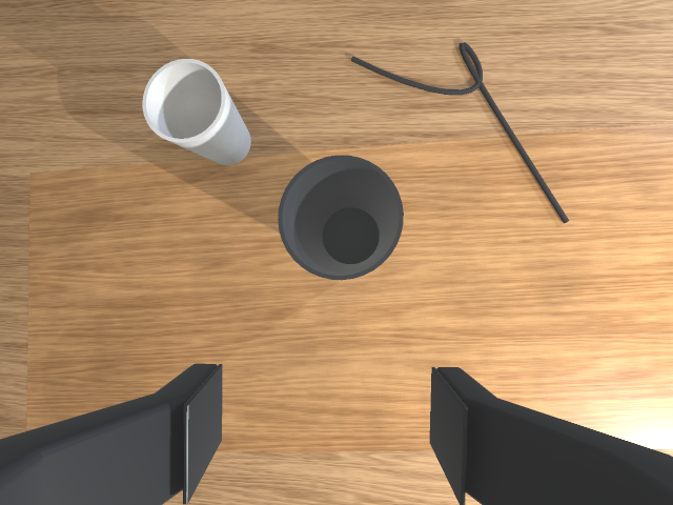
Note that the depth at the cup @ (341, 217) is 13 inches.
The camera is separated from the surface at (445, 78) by 13.1 inches.
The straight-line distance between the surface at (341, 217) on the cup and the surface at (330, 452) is 7.2 inches.
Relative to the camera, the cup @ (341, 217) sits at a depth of 13 inches.
